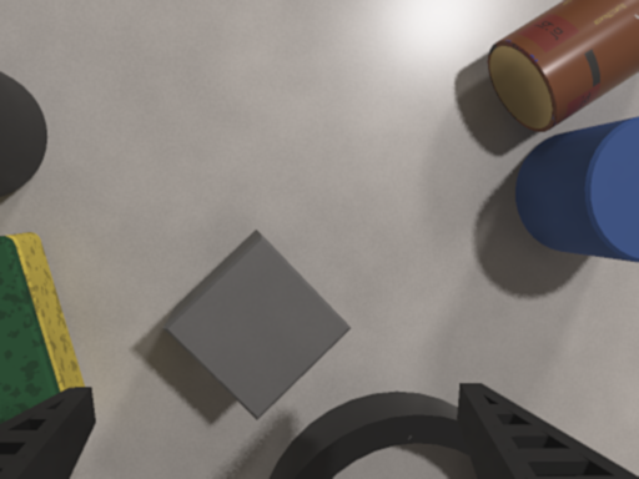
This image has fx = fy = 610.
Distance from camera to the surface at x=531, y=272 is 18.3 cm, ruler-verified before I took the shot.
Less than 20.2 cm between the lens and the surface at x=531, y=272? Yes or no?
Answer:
yes
